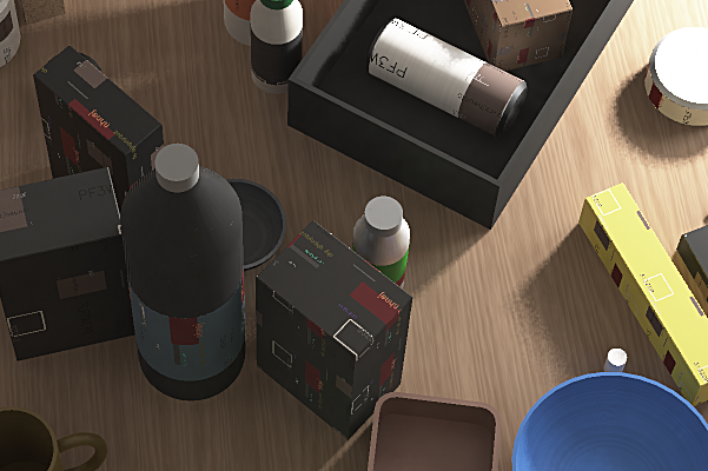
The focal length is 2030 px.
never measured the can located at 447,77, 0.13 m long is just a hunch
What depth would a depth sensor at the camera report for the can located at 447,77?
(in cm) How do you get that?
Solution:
Real size: about 13.8 cm
Edge pixels: (373, 40), (518, 113)
Apparent size = sqrt((518 - 373)^2 + (113 - 40)^2) = 162 px
Depth = focal length * real size / apparent size = 2030 * 13.8 / 162 = 172.9 cm
